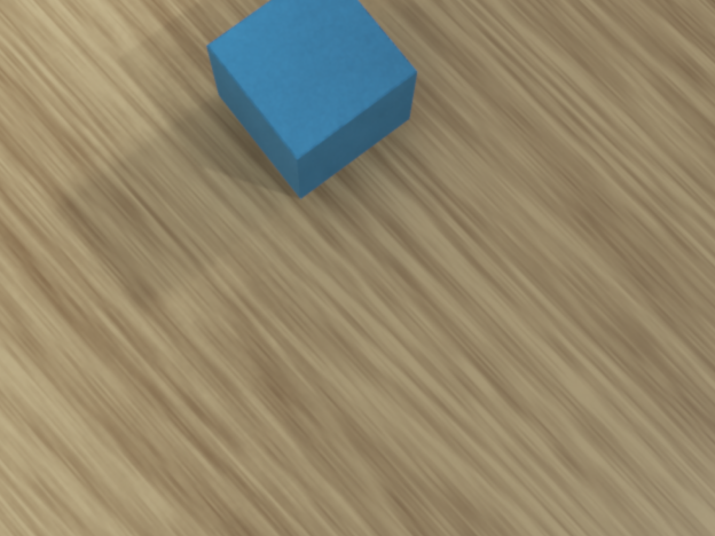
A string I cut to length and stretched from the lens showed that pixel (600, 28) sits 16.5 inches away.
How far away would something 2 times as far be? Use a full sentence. Going by the figure you gave, it's 33 inches.
